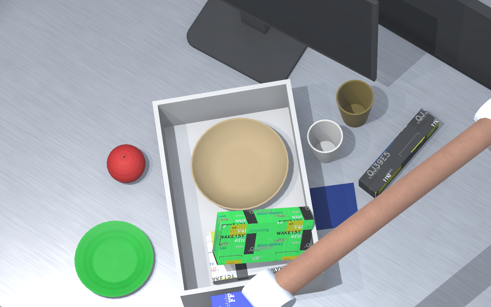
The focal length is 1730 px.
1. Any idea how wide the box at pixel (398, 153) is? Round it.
The box at pixel (398, 153) measures 5 cm across.
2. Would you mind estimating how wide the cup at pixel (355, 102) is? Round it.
The physical width of the cup at pixel (355, 102) comes out to 7 cm.
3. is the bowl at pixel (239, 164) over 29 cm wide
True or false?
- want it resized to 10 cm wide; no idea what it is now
False
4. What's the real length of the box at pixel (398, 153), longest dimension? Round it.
The span of the box at pixel (398, 153) along its longest direction is 19 cm.
